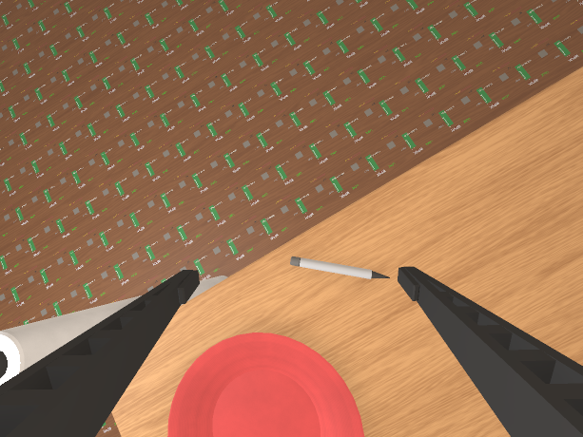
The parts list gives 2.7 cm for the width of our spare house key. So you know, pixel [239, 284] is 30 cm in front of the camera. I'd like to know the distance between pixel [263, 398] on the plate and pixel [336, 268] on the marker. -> about 15.5 cm
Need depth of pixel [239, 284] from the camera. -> 30 cm
